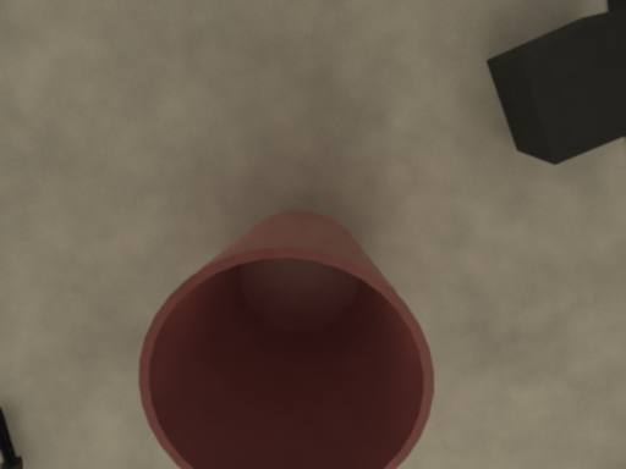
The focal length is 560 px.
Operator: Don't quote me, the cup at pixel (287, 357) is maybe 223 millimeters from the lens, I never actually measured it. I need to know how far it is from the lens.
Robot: 242 millimeters
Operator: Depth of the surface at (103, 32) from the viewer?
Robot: 230 millimeters
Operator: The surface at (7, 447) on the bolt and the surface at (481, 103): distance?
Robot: 279 millimeters
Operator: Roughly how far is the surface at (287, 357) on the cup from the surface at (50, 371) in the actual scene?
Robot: 123 millimeters
